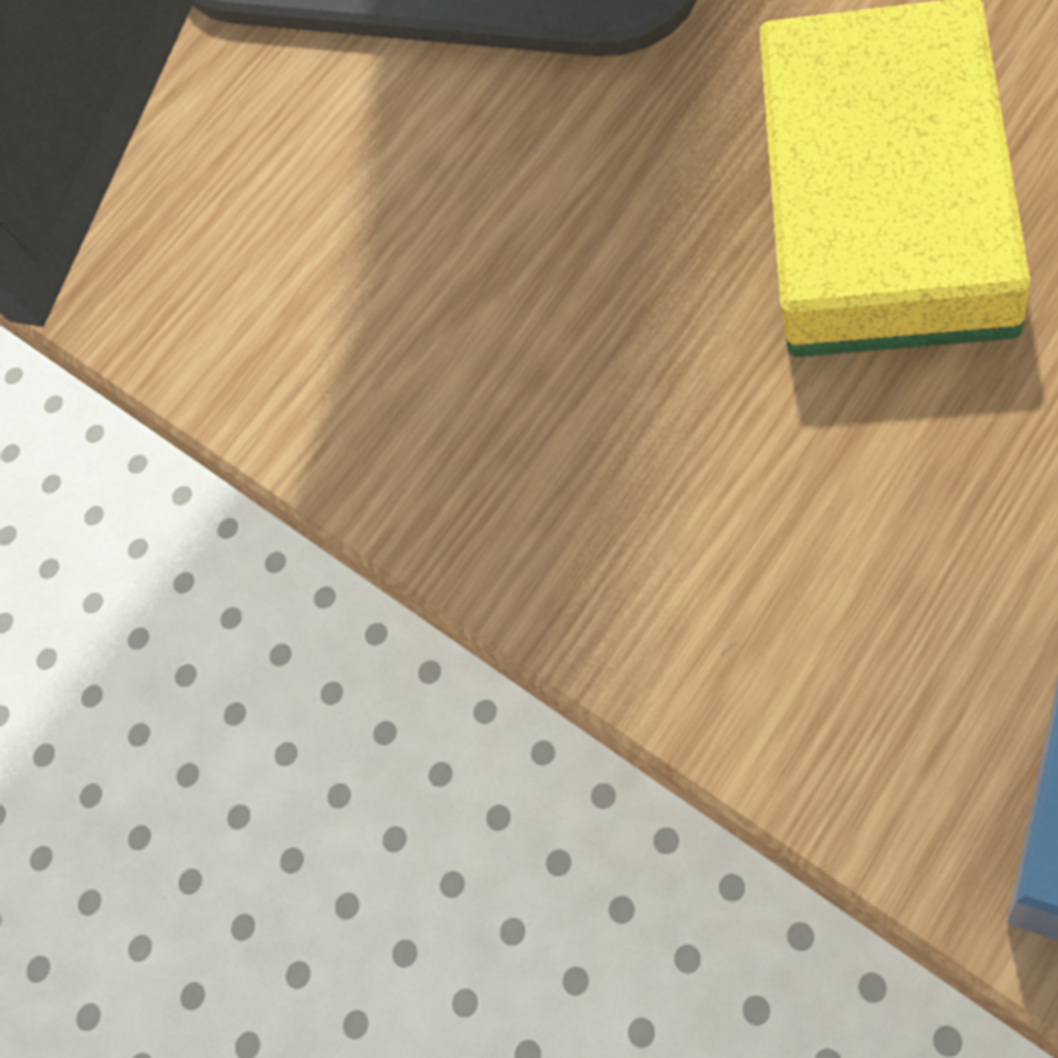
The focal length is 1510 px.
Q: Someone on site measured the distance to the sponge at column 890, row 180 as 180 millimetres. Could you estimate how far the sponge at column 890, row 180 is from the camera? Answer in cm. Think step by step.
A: Depth ≈ 18.0 cm, as given
No estimate is needed, so the answer is 18.0 cm.
